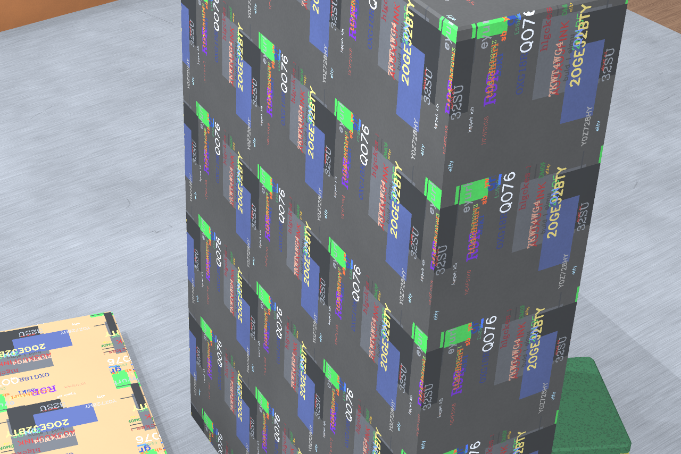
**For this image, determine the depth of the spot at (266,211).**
529 millimetres

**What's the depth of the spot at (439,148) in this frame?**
404 millimetres

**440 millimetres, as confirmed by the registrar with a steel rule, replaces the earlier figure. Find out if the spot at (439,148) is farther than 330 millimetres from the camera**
yes

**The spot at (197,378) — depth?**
708 millimetres

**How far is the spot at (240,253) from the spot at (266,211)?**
44 millimetres

